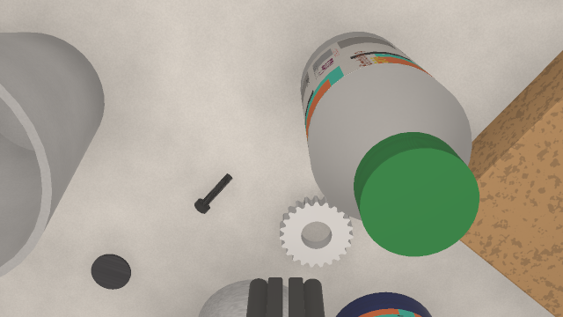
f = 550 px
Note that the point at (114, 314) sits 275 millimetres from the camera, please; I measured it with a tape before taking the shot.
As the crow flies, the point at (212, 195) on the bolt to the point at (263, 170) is 25 millimetres.
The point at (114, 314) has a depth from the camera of 275 millimetres.
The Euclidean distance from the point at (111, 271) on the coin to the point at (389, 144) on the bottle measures 182 millimetres.
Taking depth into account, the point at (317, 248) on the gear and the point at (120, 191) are 94 millimetres apart.
